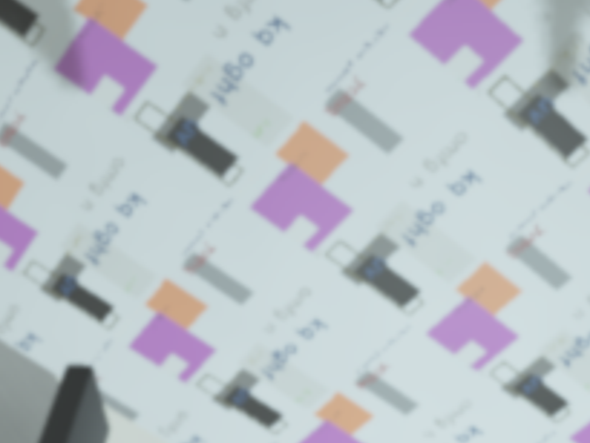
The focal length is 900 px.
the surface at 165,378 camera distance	0.244 m
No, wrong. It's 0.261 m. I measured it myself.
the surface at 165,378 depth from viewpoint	0.261 m
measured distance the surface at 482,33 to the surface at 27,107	0.112 m
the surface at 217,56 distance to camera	0.209 m
